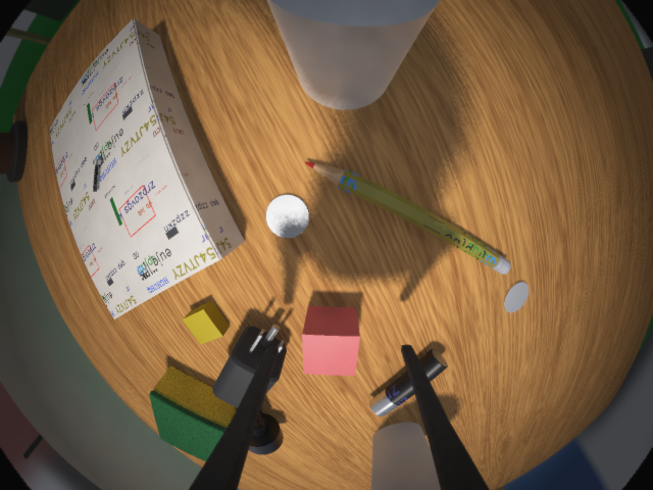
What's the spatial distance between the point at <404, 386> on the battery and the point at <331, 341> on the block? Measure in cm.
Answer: Straight-line distance, the point at <404, 386> on the battery to the point at <331, 341> on the block: 7.8 cm.
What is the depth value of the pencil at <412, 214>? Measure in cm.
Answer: Measured from the camera, the pencil at <412, 214> is 11.5 cm away.
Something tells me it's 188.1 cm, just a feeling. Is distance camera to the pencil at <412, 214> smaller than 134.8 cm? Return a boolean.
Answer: true
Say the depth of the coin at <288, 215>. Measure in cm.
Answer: The camera depth at the coin at <288, 215> is 12.5 cm.
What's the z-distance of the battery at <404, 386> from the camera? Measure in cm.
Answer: Measured from the camera, the battery at <404, 386> is 14.1 cm away.
